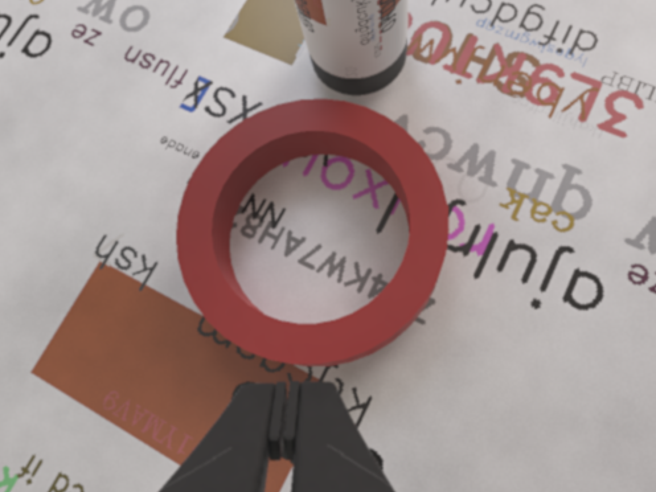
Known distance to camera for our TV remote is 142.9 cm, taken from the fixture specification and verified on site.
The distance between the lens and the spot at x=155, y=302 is 23.7 cm.
